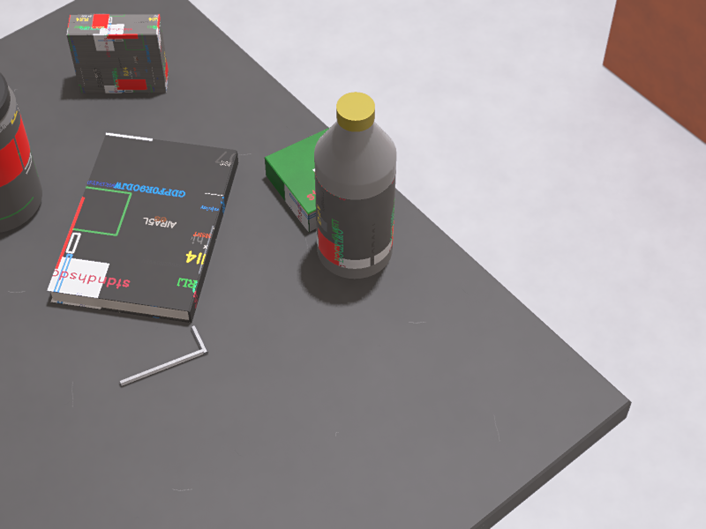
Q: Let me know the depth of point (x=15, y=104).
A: approximately 110.3 cm
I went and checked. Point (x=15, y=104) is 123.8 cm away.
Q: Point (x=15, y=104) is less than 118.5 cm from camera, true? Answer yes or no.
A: no
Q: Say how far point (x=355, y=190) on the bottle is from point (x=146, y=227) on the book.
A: approximately 23.9 cm
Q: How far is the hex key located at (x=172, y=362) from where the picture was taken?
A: approximately 122.8 cm
